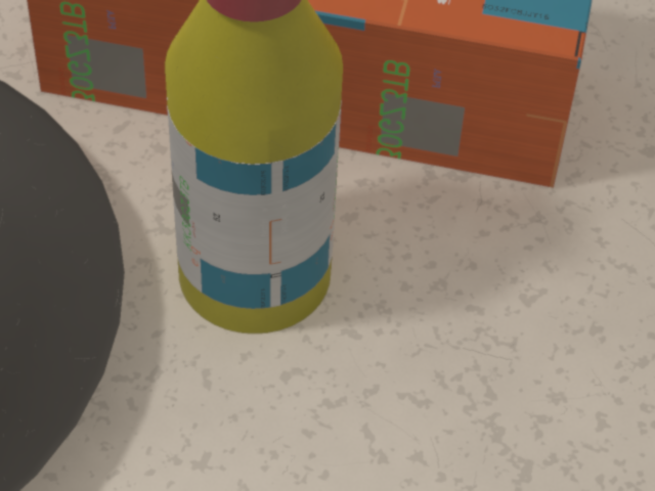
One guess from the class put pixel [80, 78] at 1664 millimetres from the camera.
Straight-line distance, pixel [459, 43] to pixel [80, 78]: 150 millimetres.
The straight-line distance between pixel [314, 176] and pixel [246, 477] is 100 millimetres.
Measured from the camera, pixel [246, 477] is 523 millimetres away.
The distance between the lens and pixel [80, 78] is 613 millimetres.
